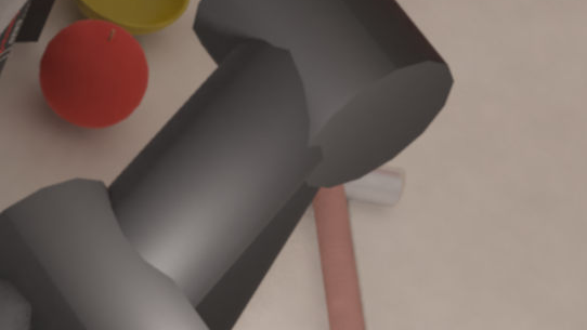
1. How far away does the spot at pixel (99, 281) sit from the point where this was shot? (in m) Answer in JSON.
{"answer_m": 1.37}
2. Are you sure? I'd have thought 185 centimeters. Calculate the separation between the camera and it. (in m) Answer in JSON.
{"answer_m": 1.37}
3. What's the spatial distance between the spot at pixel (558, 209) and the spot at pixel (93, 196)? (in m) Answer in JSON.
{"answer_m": 0.79}
